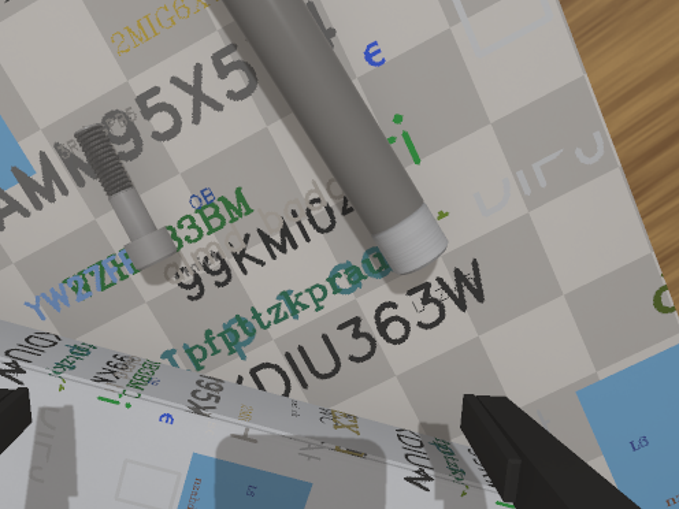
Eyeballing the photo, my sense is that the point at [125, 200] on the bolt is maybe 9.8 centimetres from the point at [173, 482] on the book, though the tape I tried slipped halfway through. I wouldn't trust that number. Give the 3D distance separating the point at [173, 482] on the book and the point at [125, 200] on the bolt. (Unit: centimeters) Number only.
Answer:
7.7
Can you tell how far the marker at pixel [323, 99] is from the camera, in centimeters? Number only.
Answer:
12.7
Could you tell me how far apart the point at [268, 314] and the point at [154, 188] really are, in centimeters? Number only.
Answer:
4.9
